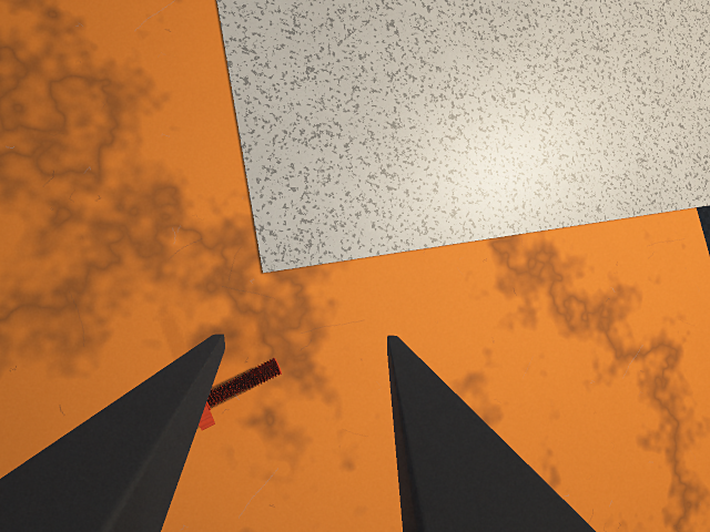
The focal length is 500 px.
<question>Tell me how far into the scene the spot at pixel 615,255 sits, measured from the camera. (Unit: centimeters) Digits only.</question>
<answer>28.2</answer>
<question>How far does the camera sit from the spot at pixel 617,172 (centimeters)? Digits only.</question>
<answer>28.9</answer>
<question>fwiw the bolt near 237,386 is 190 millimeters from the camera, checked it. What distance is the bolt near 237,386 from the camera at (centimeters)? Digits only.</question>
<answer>19</answer>
